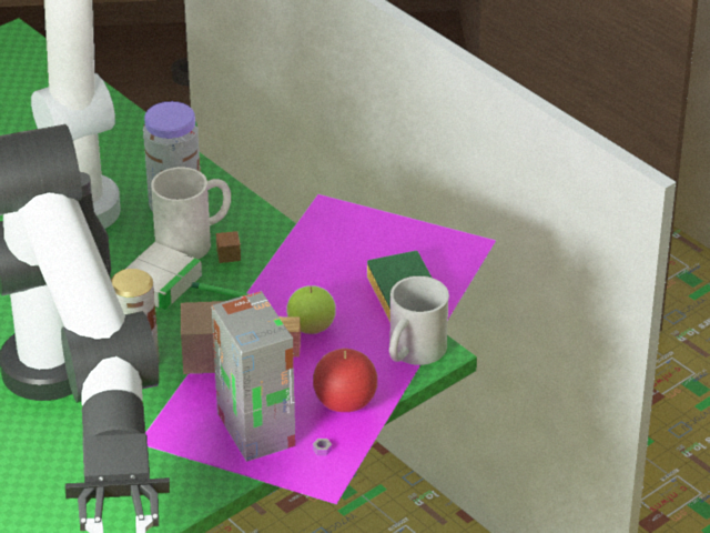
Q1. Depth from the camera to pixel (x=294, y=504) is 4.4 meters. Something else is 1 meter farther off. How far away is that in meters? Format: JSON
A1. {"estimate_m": 5.4}

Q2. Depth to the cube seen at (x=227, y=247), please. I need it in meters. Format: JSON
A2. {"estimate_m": 3.55}

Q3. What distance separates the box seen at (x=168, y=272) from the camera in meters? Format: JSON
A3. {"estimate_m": 3.5}

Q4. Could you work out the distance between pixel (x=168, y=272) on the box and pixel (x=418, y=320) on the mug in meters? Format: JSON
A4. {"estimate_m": 0.42}

